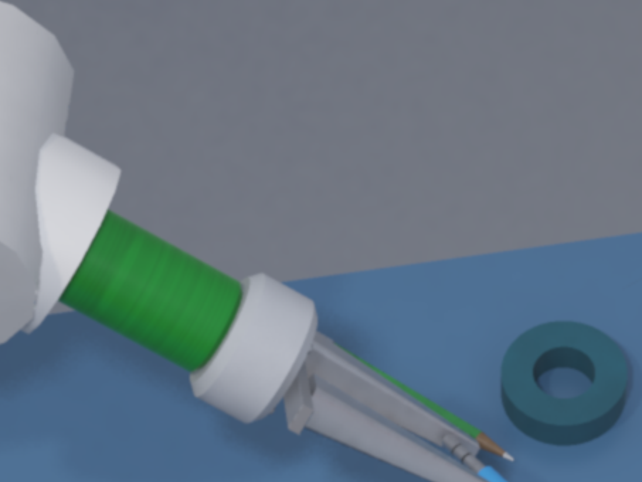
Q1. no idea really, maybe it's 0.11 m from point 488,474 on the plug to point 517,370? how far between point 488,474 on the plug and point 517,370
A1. 0.17 m

